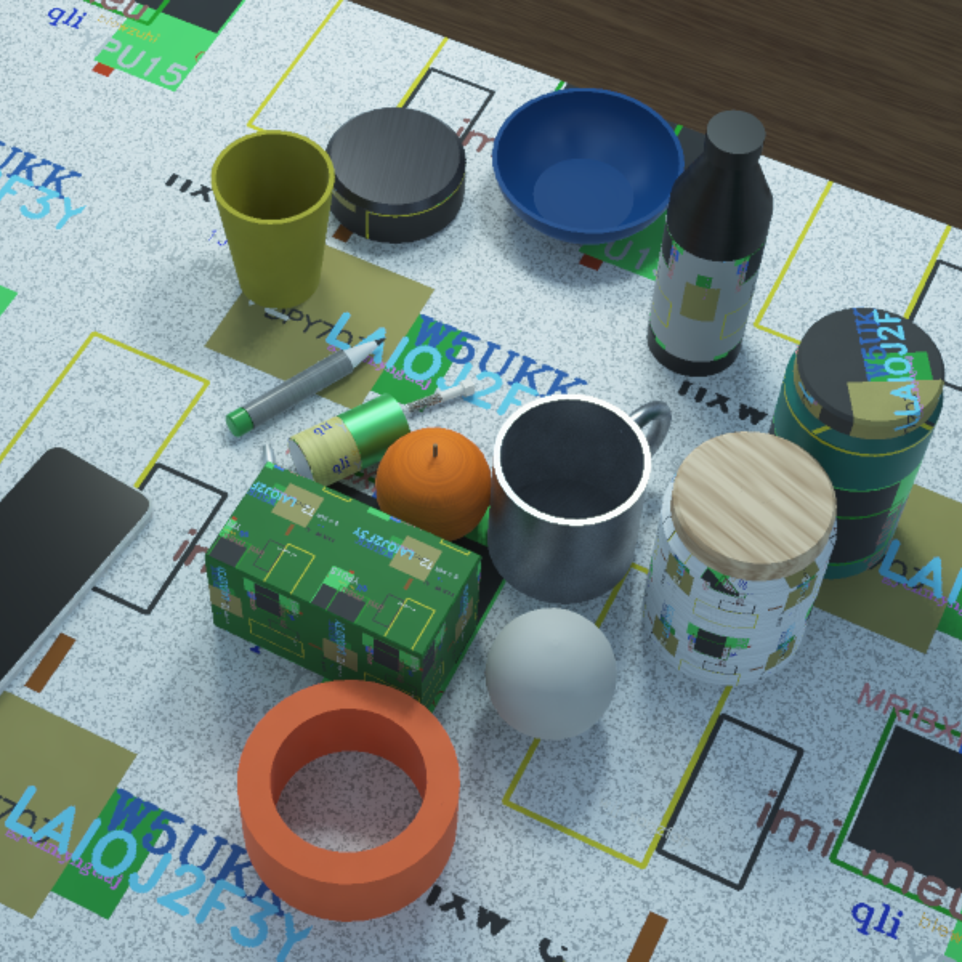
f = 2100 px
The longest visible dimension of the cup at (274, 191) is 101 mm.
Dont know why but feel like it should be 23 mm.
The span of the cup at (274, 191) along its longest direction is 101 mm.
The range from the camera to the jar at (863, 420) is 1010 mm.
